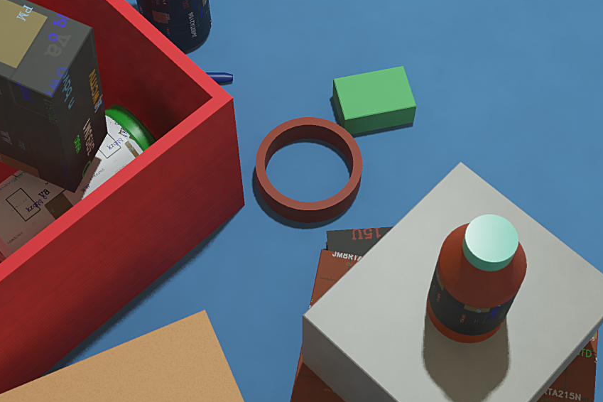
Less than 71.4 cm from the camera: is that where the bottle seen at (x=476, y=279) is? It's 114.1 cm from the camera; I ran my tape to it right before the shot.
no
